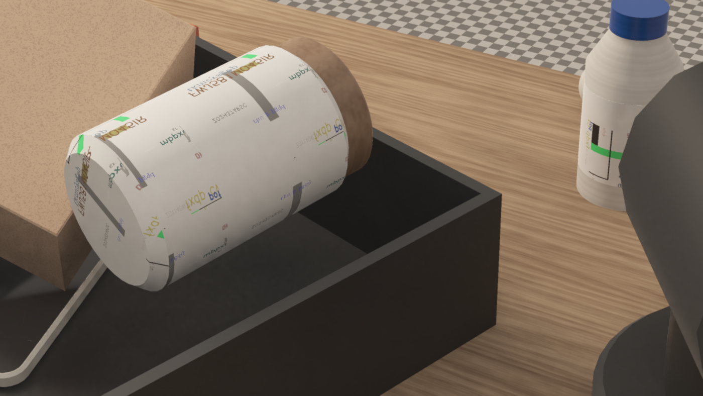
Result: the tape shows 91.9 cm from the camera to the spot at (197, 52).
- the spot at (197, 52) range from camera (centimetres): 91.9
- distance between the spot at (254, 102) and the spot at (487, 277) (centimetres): 16.2
